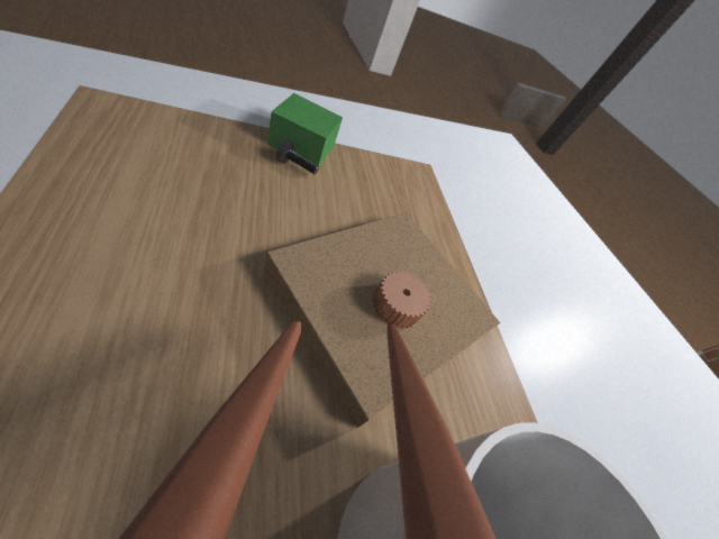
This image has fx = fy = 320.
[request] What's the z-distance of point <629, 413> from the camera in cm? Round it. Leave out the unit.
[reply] 30
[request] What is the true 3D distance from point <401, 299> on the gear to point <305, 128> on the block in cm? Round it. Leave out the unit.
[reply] 21
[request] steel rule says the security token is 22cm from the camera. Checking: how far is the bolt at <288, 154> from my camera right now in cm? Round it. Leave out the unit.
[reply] 33
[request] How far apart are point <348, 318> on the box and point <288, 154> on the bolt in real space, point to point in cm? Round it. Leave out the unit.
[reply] 20
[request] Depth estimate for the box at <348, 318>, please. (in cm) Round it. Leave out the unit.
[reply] 23
